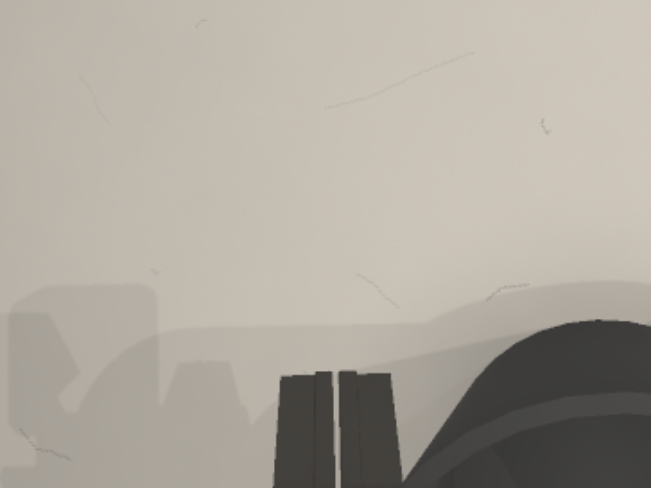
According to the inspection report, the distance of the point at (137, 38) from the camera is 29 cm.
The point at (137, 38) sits 29 cm from the camera.
